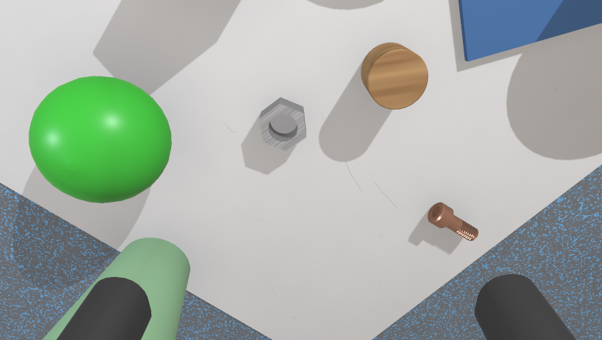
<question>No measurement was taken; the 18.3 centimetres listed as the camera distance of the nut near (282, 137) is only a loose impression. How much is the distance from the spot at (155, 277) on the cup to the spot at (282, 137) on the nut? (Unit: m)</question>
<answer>They're about 0.117 m apart.</answer>
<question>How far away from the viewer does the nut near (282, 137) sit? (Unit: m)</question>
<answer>About 0.231 m.</answer>
